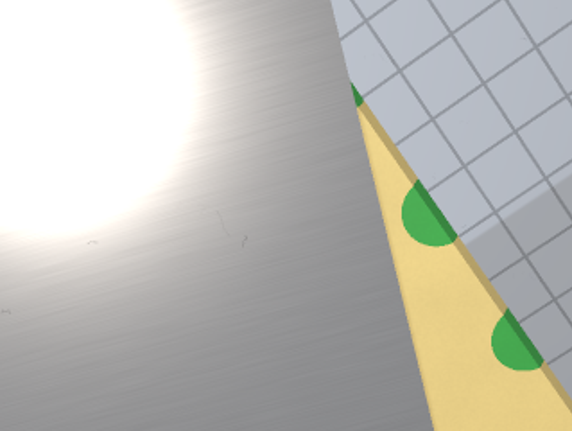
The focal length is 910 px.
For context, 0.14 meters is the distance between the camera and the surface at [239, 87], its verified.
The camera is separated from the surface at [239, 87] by 0.14 meters.
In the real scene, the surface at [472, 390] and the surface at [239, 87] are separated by 0.07 meters, point to point.
